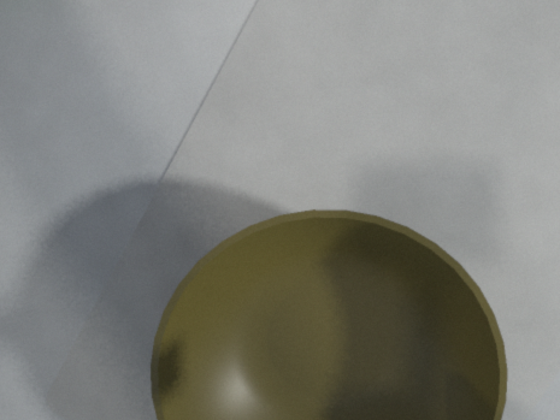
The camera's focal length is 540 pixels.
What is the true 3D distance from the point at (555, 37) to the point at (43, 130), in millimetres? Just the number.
230

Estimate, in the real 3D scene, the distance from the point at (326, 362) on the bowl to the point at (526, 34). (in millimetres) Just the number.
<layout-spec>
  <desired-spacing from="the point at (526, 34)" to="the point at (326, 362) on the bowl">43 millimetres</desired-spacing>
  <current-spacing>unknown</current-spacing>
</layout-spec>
173

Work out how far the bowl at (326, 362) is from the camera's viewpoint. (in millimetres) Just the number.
257

